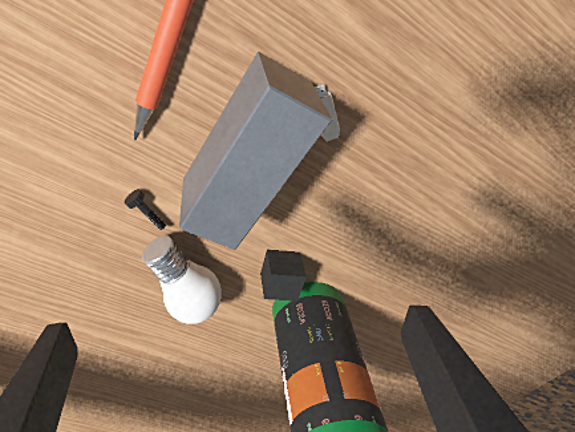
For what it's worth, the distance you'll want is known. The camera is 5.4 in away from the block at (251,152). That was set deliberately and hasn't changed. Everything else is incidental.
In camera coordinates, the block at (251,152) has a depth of 5.4 in.
